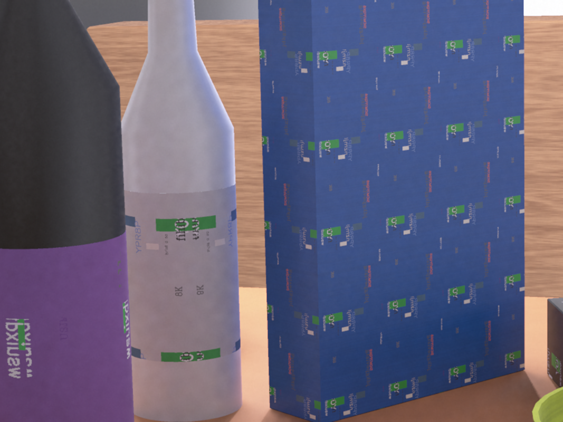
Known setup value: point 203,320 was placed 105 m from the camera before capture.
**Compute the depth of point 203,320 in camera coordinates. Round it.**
I think there's been a mix-up: it looks like 105 cm, not 105 m.

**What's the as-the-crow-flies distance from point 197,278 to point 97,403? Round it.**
21 cm.

